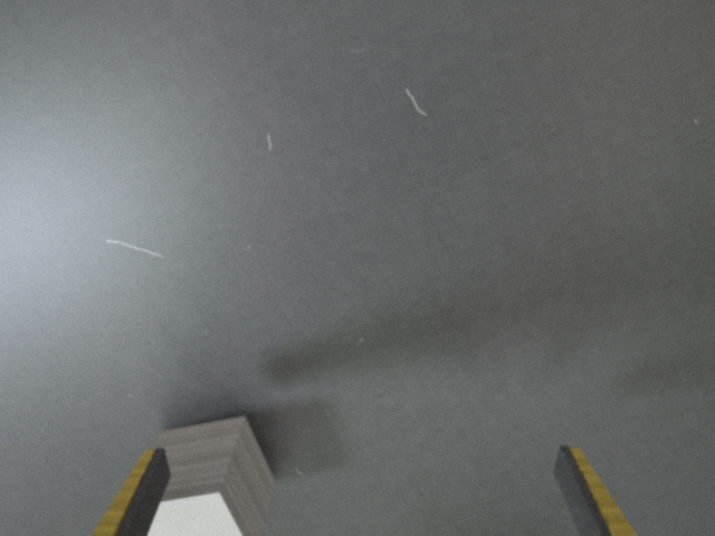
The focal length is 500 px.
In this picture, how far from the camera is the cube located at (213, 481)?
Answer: 12.9 centimeters.
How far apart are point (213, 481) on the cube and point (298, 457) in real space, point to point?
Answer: 3.4 centimeters.
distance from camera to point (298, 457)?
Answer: 15.7 centimeters.
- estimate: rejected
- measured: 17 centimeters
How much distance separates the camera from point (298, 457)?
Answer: 17 centimeters.
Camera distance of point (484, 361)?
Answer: 15 centimeters.
